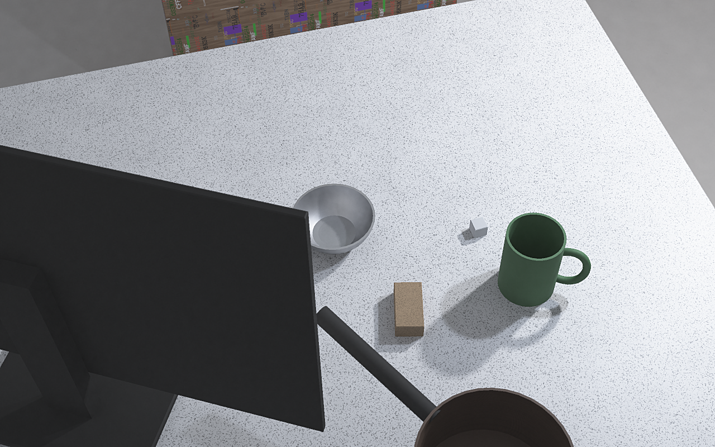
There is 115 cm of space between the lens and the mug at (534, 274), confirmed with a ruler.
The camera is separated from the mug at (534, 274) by 115 cm.
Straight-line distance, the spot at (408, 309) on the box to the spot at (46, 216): 47.8 cm.
